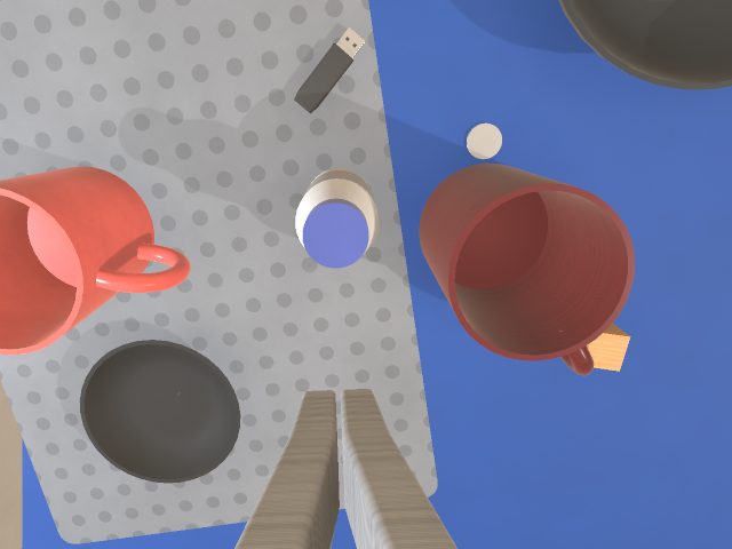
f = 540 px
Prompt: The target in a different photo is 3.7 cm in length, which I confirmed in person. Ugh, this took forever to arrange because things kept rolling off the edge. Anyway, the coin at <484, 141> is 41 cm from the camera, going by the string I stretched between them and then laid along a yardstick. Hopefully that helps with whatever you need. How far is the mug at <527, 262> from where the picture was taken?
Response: about 43.5 cm

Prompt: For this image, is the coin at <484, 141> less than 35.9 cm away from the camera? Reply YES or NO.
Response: NO

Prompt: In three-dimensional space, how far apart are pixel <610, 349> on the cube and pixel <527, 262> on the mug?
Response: about 9.1 cm

